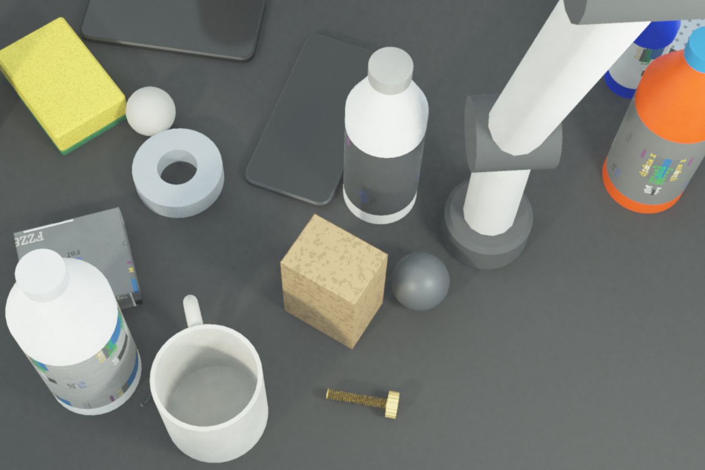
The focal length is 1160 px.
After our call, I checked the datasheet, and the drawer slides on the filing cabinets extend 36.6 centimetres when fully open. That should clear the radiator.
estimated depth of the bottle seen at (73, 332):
72.5 centimetres
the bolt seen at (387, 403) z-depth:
83.5 centimetres
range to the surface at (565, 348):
87.6 centimetres
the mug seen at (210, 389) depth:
85.2 centimetres
